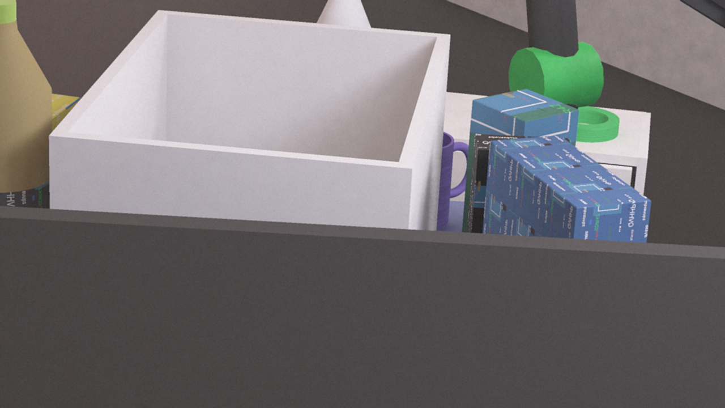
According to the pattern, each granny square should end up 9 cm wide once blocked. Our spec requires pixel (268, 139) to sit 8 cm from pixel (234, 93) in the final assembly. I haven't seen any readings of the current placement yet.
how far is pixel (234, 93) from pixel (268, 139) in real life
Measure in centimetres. 6
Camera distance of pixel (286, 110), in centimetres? 188
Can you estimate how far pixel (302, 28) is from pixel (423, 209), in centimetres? 28
